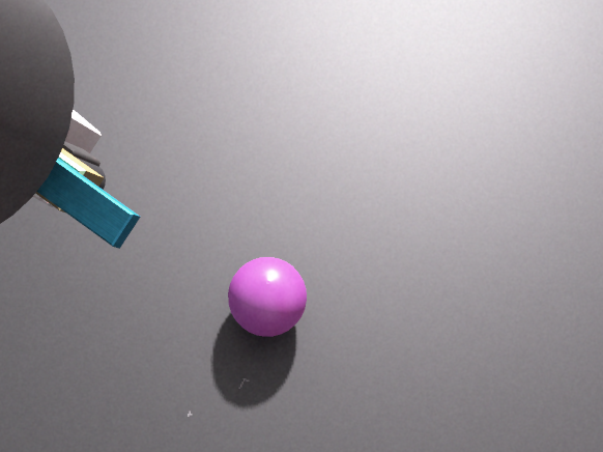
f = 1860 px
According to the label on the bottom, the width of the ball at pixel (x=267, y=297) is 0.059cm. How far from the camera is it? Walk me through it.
0.059cm can't be right, so I'll go by the picture.
Actual size ≈ 2.8 cm
Edges: (228, 297), (306, 297)
Size in the image = 306 - 228 = 78 px
Depth = focal length * actual size / size in the image = 1860 * 2.8 / 78 = 66.8 cm
